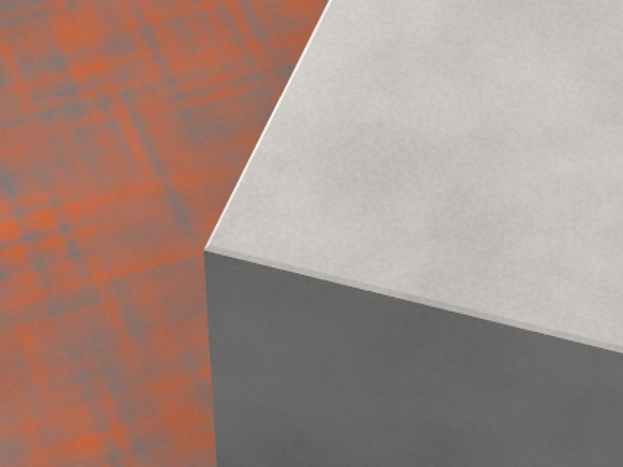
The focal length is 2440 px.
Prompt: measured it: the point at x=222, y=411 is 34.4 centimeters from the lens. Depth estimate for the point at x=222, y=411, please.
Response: 34.4 centimeters

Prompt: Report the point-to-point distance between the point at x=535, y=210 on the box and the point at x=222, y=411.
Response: 5.5 centimeters

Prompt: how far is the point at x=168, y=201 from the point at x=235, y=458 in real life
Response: 6.7 centimeters

